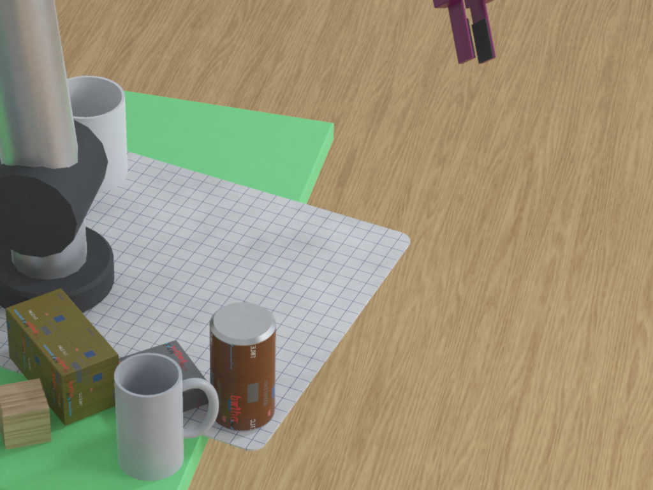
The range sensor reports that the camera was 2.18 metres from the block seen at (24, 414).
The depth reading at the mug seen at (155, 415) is 2.12 metres.
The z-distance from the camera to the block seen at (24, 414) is 2.18 metres.
